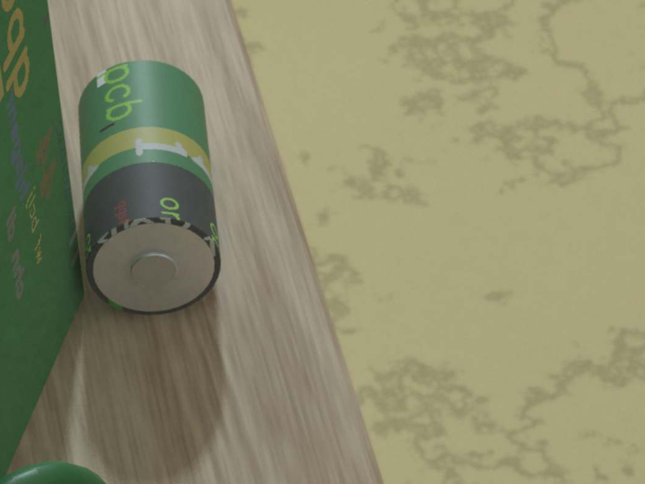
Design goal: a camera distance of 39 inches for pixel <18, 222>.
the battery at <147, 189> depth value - 24 inches
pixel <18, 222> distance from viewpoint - 22 inches
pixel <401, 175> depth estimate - 72 inches
